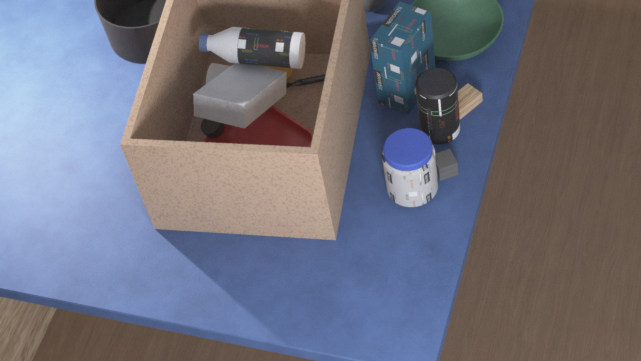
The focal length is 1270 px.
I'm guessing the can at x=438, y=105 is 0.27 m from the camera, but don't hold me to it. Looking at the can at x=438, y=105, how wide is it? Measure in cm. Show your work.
Distance from the camera ≈ 202.0 cm
Edge pixels: (417, 108), (458, 104)
Size in pixels = √((458 − 417)² + (108 − 104)²) = 41 px
Actual size = distance from the camera × size in pixels ÷ focal length = 202.0 × 41 ÷ 1270 = 6.5 cm
